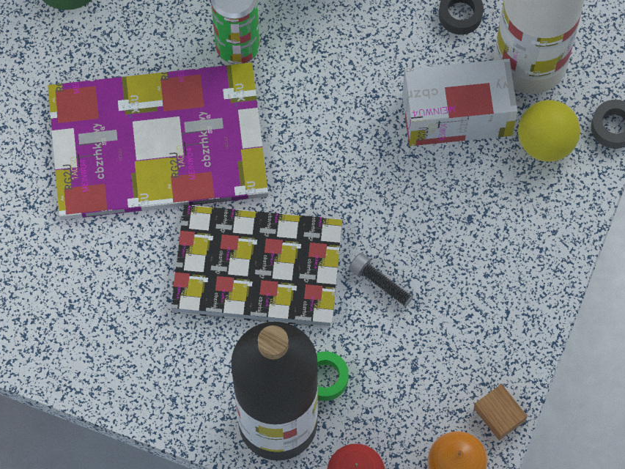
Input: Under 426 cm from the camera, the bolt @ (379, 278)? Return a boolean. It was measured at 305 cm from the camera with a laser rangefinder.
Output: True
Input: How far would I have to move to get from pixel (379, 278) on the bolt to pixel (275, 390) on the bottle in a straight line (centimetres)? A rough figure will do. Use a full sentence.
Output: The vector from pixel (379, 278) on the bolt to pixel (275, 390) on the bottle has a length of 40 cm.
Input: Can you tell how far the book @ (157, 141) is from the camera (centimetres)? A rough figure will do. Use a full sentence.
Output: Relative to the camera, the book @ (157, 141) sits at a depth of 313 cm.
